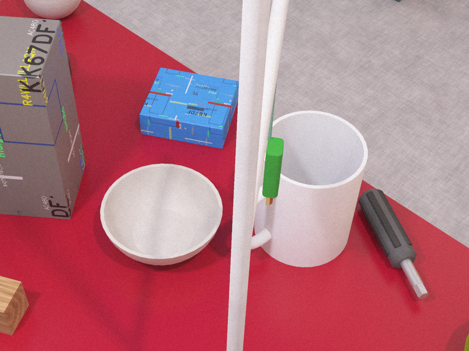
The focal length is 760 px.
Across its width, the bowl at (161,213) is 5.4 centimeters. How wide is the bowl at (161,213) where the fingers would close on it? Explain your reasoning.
Physical span ≈ 5.4 cm, as given
So the width is 5.4 cm.
